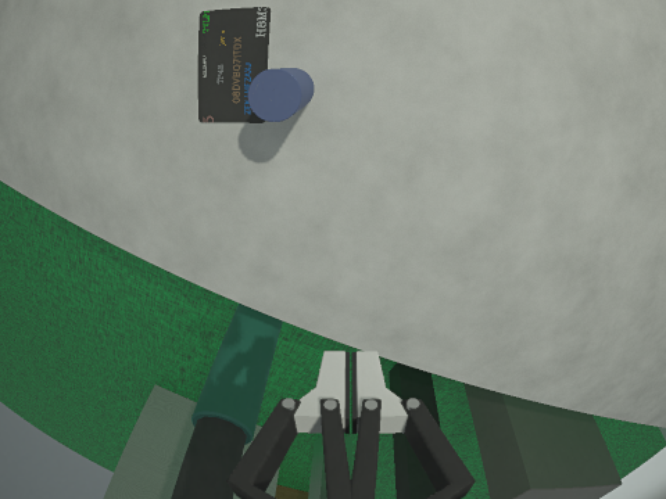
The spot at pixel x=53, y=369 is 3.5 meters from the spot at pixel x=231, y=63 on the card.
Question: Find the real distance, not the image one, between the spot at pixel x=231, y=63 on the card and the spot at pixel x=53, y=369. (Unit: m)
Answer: I get 3.5 meters.

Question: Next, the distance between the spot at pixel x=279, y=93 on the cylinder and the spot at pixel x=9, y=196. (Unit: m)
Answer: It comes to 2.407 meters.

